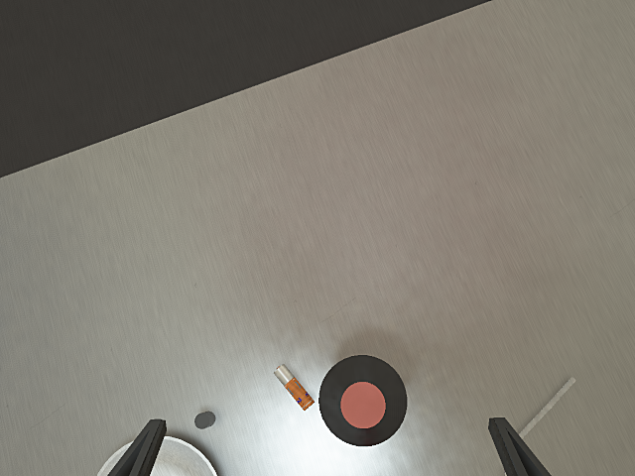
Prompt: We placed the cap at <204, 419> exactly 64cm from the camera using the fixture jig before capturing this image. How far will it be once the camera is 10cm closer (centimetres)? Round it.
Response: It works out to 54cm.

